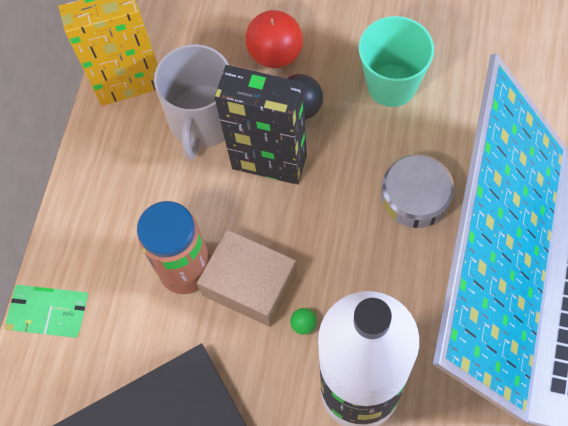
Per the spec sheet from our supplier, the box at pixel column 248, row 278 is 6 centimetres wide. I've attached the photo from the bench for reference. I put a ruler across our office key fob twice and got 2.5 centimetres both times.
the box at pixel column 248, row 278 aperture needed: 6 centimetres
